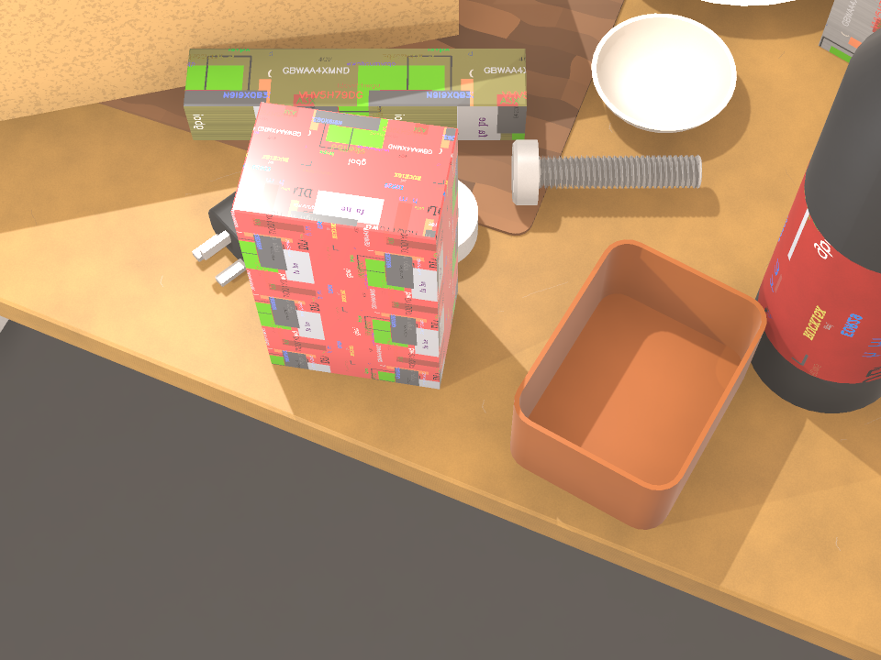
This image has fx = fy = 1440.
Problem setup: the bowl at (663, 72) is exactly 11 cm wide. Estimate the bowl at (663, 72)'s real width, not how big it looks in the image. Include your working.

True span ≈ 11.0 cm (given)
There's nothing to calculate: the width is 11.0 cm.
